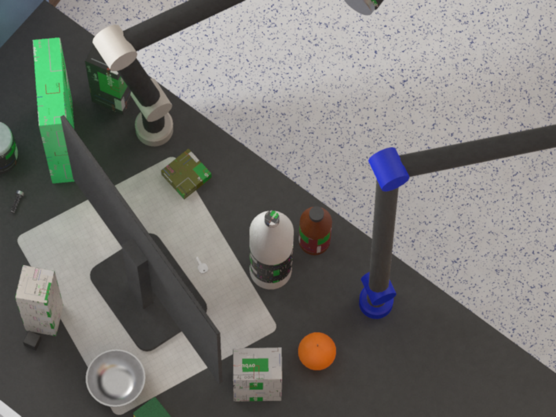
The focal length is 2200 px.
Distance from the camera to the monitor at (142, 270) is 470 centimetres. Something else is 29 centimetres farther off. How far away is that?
499 centimetres

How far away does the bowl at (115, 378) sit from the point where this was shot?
~488 centimetres

